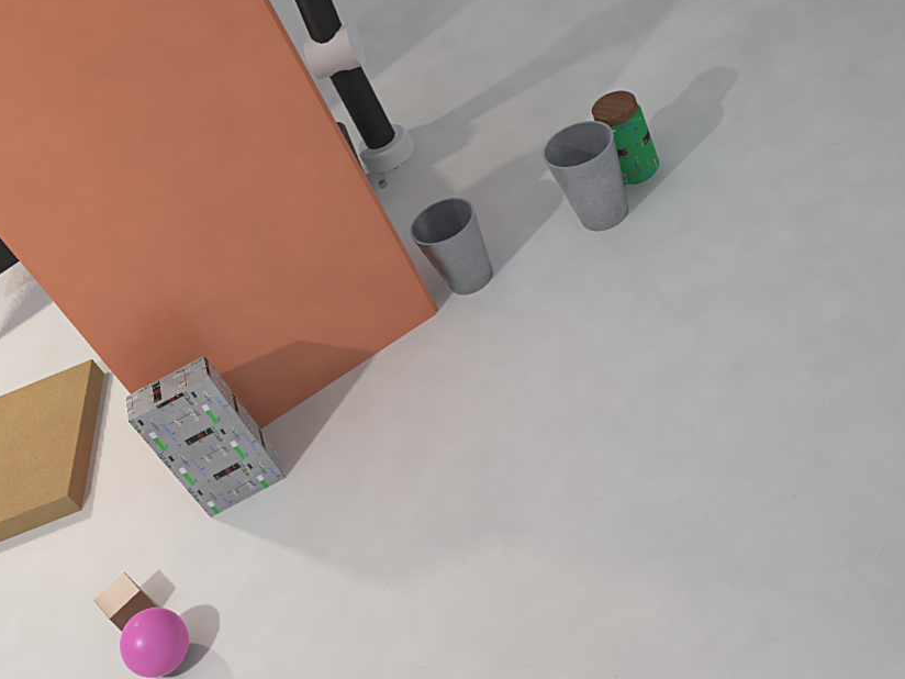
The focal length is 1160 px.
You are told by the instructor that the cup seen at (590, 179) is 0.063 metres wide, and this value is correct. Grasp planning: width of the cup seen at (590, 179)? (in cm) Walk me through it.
Physical size ≈ 6.3 cm (your figure)
Answer: 6.3 cm
